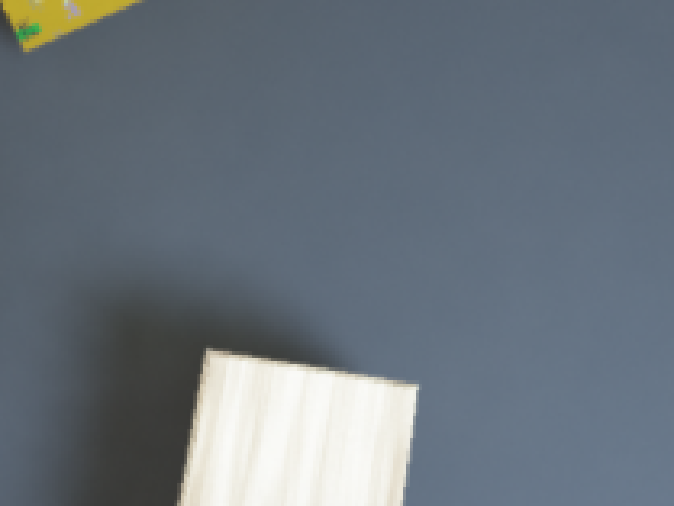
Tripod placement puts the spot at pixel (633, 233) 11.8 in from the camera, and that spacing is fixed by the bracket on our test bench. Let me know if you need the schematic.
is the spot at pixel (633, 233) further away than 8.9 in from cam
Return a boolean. true
